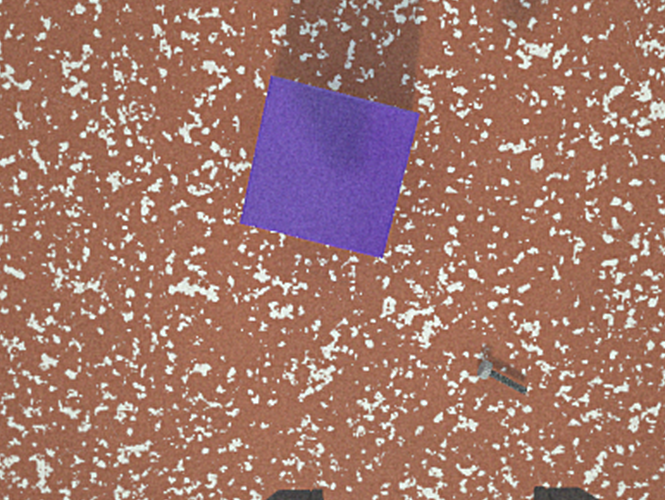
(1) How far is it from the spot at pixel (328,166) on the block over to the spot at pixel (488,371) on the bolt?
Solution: My estimate is 10.5 centimetres.
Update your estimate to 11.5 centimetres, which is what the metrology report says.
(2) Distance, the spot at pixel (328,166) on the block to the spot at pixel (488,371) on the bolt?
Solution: It's 11.5 centimetres.
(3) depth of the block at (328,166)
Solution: Depth: 17.4 centimetres.
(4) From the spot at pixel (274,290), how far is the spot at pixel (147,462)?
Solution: 10.1 centimetres
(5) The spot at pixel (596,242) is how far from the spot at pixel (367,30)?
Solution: 12.8 centimetres
